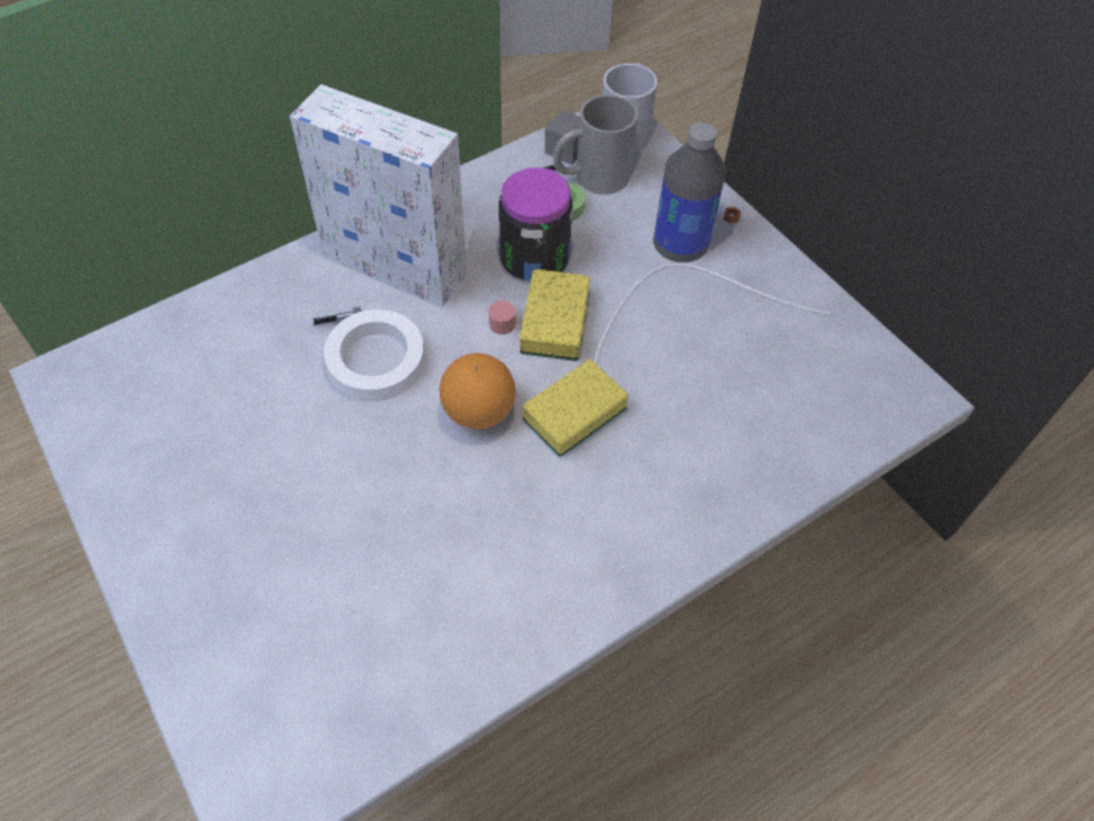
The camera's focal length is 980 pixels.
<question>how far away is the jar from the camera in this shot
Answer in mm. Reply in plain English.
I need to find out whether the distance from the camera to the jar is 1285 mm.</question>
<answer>The depth of the jar is 1091 mm.</answer>
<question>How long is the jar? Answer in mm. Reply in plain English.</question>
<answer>The true length of the jar, not its pixel size, is 114 mm.</answer>
